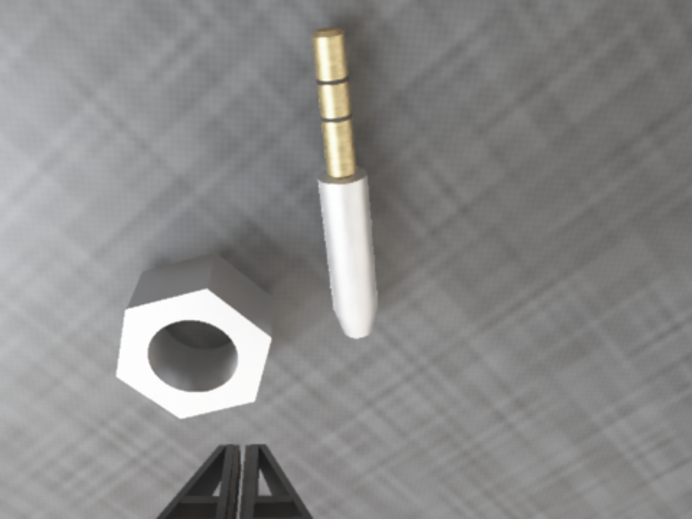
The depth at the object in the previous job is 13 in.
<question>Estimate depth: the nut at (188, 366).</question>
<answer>About 6.2 in.</answer>
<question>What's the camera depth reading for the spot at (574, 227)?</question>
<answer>About 6.1 in.</answer>
